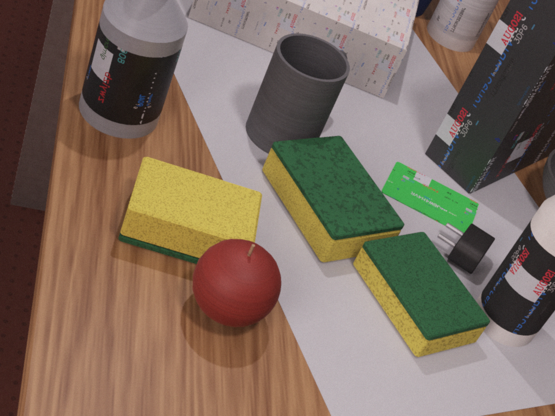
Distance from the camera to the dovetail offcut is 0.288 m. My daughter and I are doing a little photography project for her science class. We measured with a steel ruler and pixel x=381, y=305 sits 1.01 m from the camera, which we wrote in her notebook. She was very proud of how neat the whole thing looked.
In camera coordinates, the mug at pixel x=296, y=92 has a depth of 1.072 m.
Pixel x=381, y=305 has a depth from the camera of 1.01 m.
